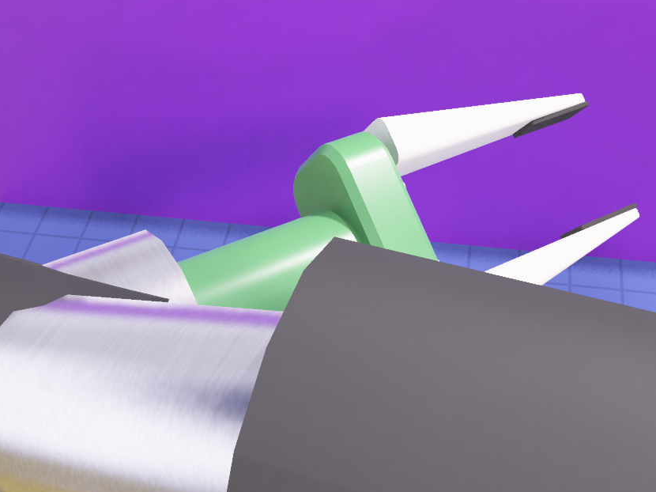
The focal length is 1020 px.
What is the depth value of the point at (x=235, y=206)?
approx. 848 mm
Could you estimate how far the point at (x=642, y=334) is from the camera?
approx. 217 mm
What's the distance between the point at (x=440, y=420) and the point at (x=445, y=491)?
approx. 14 mm
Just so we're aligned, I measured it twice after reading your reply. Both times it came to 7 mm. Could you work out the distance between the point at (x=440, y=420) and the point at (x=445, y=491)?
7 mm
